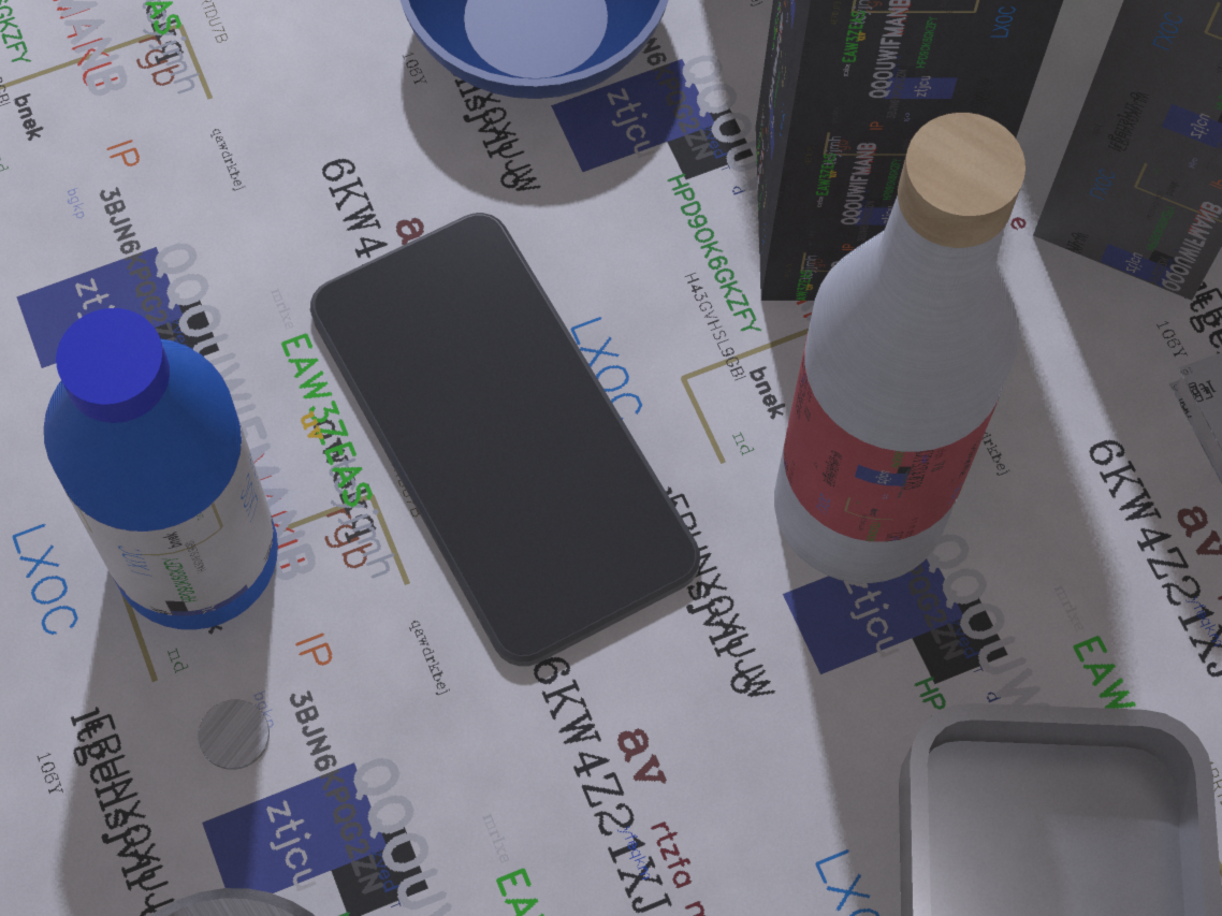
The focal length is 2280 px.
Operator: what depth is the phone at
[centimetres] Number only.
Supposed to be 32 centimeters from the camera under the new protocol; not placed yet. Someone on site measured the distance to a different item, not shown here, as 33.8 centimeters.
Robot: 79.3
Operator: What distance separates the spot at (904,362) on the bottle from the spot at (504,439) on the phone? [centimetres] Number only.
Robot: 19.5
